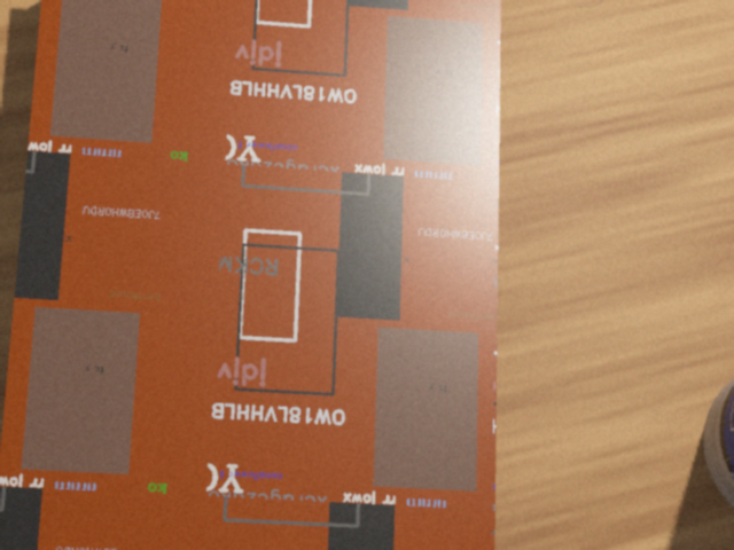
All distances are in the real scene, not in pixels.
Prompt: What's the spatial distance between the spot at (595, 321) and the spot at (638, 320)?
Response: 0.013 meters.

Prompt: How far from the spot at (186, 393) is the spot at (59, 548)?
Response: 0.052 meters.

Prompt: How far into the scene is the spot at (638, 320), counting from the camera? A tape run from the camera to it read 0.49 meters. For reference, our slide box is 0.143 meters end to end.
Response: 0.49 meters.

